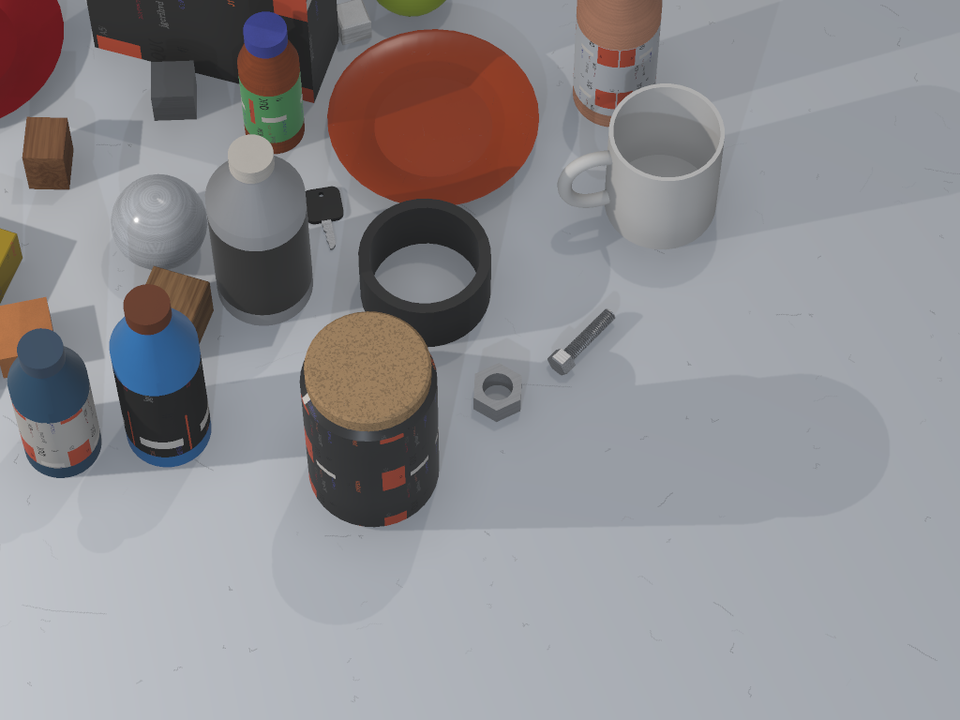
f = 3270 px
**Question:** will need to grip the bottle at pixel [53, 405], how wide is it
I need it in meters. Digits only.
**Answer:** 0.05

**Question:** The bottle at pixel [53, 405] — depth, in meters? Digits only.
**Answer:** 2.12

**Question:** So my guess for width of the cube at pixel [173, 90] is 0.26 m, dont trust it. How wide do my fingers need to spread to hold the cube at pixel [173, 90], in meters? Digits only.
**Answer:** 0.03

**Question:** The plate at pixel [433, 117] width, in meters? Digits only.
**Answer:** 0.15

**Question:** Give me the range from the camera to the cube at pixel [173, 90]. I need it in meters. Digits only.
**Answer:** 2.32

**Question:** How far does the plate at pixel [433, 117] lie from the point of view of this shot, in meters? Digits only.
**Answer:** 2.34

